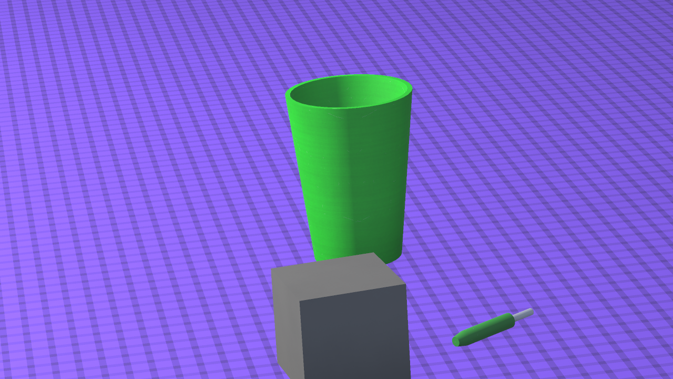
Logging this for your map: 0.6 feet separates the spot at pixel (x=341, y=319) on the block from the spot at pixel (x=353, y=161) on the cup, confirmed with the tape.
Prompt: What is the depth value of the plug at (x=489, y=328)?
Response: 4.3 feet

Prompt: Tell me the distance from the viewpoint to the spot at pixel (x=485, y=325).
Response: 4.3 feet

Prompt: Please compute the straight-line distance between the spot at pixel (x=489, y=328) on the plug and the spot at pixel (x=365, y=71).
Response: 1.9 feet

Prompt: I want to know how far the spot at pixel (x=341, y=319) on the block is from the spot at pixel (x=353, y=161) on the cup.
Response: 0.6 feet

